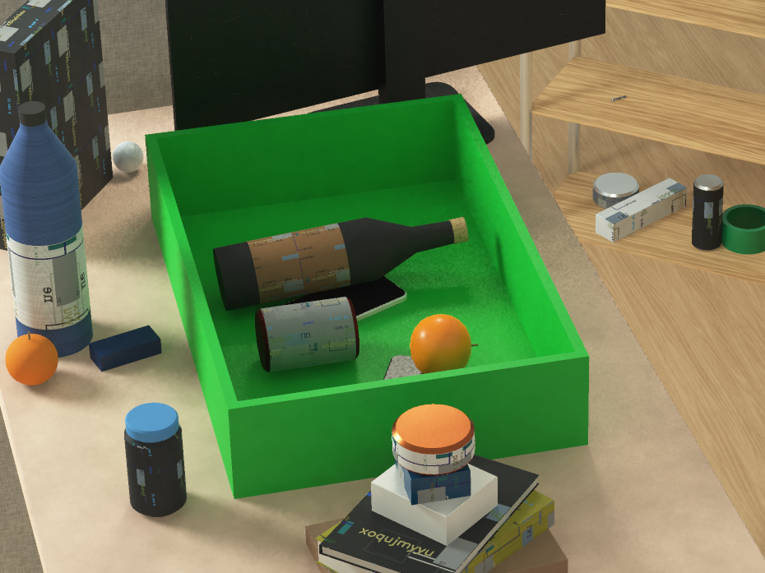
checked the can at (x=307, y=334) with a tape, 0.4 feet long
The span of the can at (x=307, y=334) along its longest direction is 0.4 feet.
